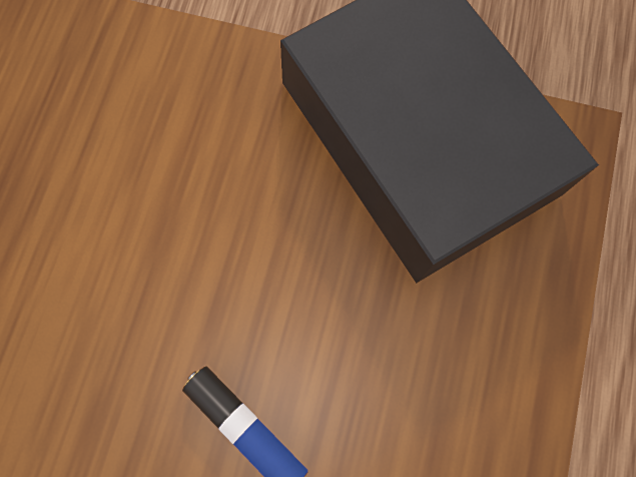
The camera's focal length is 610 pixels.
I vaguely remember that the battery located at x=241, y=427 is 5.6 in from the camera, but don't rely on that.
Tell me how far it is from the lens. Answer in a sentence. The camera is separated from the battery located at x=241, y=427 by 7.1 in.
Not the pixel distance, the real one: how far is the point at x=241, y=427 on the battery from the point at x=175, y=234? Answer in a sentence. From the point at x=241, y=427 on the battery to the point at x=175, y=234 it is 2.7 in.
